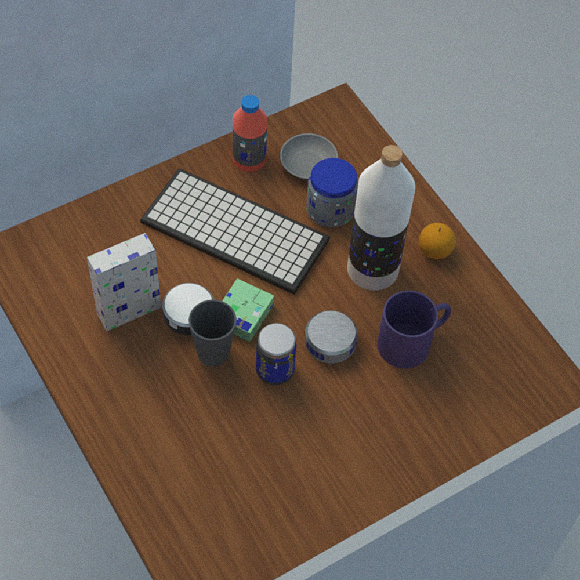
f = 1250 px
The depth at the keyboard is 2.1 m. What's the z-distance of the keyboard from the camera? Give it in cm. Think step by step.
Distance = 210.0 cm (from the question)
Answer: 210.0 cm
